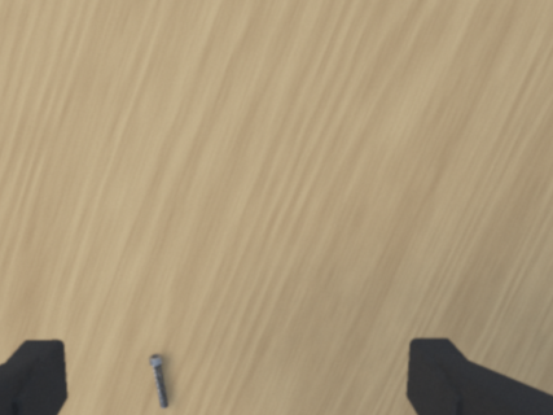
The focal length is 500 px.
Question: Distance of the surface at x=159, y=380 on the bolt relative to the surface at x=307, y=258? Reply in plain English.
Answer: The surface at x=159, y=380 on the bolt and the surface at x=307, y=258 are 0.066 metres apart.

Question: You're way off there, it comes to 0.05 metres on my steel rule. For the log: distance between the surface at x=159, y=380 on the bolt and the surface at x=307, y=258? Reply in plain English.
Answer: Measured in 3D, the distance from the surface at x=159, y=380 on the bolt to the surface at x=307, y=258 is 0.05 metres.

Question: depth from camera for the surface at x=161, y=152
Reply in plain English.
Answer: The surface at x=161, y=152 sits 0.122 metres from the camera.

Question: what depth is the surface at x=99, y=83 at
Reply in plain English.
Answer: In camera coordinates, the surface at x=99, y=83 has a depth of 0.117 metres.

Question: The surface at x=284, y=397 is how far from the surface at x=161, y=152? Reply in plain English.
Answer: From the surface at x=161, y=152 to the surface at x=284, y=397 it is 0.074 metres.

